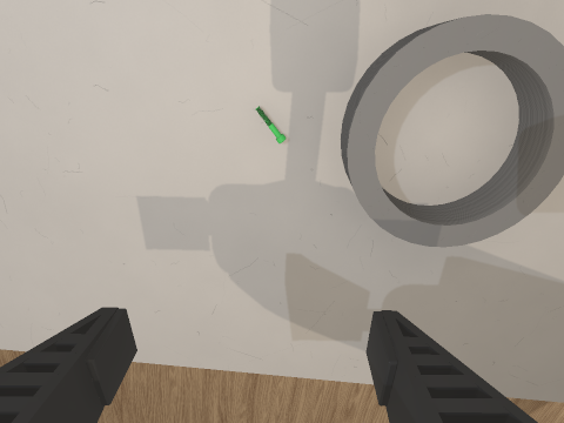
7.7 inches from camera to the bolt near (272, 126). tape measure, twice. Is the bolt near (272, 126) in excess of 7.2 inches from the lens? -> Yes.
